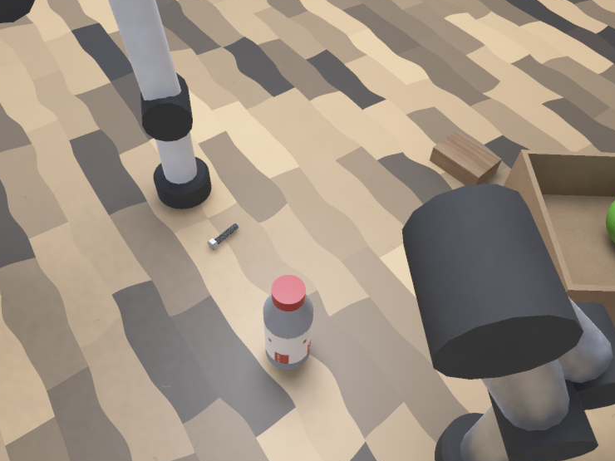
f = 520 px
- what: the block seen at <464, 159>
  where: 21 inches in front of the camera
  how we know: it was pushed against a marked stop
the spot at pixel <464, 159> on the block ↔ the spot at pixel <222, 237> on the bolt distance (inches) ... 10
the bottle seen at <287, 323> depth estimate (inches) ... 14
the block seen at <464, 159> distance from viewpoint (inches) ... 21
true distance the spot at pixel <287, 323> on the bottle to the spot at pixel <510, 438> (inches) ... 6
